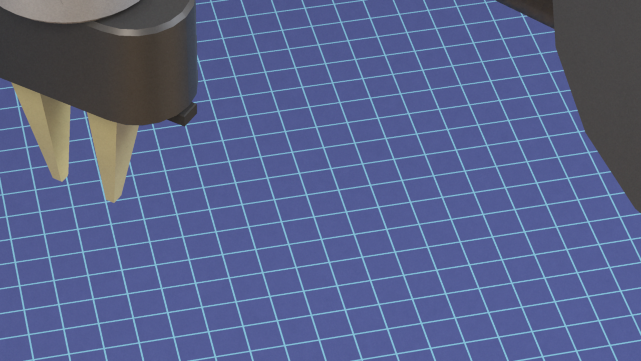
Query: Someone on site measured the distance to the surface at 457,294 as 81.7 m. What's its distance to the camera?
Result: About 81.7 inches, going by the photo. Is 81.7 m a typo?
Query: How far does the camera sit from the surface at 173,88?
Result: Roughly 34.6 inches from the viewpoint.
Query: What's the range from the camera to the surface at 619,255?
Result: Close to 83.3 inches.
